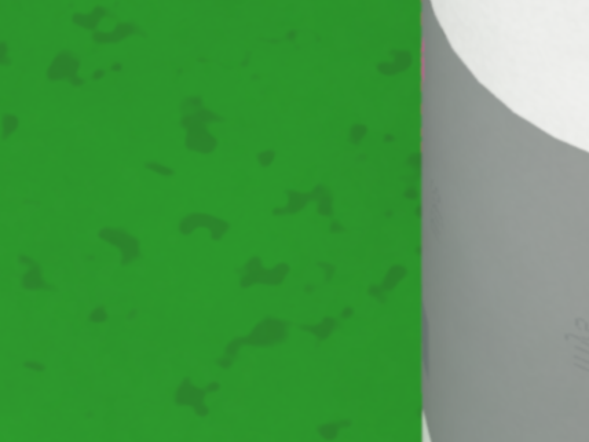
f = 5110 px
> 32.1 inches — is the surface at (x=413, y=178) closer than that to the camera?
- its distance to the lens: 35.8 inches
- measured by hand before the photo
no
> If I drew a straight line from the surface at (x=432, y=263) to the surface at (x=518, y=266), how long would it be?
about 1.3 inches
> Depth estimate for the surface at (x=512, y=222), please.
about 28.7 inches
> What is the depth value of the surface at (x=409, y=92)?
about 36.3 inches
